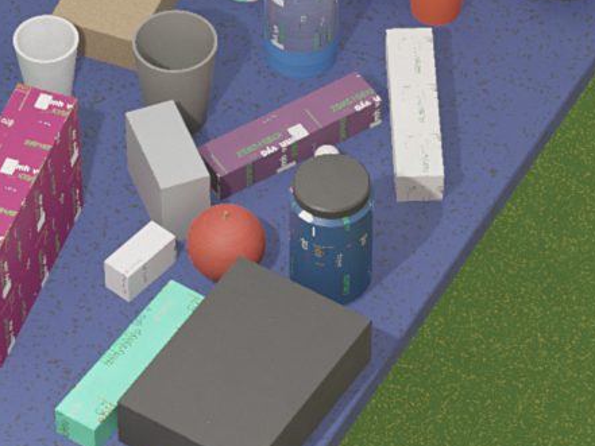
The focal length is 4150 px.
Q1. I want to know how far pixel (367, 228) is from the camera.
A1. Approximately 402 cm.

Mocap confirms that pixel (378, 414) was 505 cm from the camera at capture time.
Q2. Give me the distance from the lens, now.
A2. You said it's 505 cm.

